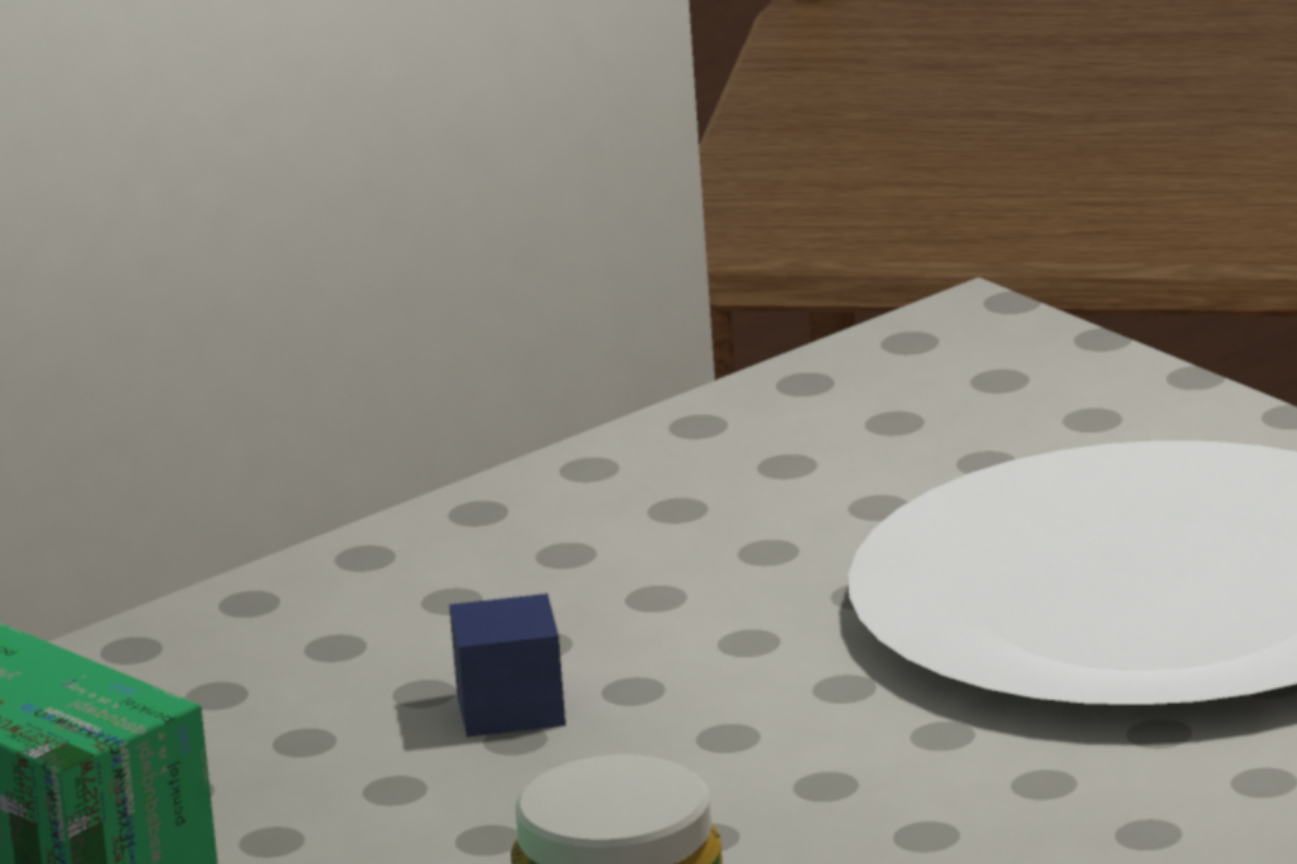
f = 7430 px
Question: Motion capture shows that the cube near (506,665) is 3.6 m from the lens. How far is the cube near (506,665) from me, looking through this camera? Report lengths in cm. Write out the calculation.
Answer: Depth = 360.0 cm (as stated)
So the depth is 360.0 cm.
